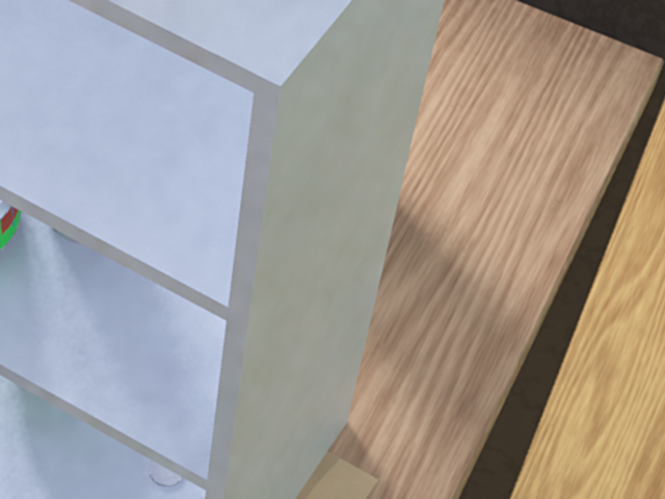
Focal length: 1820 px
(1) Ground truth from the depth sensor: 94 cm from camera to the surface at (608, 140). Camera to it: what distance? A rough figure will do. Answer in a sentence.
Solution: I'll go with the given 94 cm.
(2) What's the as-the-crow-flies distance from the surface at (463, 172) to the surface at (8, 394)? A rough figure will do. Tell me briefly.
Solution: 26 cm
